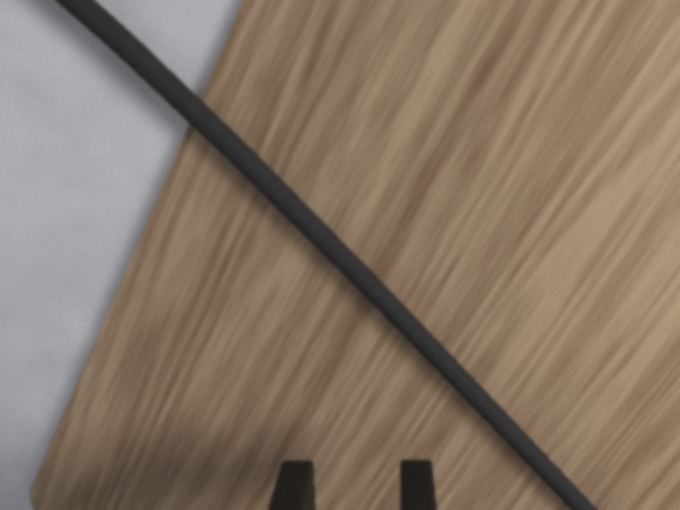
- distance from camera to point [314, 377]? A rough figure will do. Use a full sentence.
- The distance from the camera to point [314, 377] is 18 cm.
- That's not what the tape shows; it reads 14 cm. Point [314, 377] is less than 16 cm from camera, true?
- yes
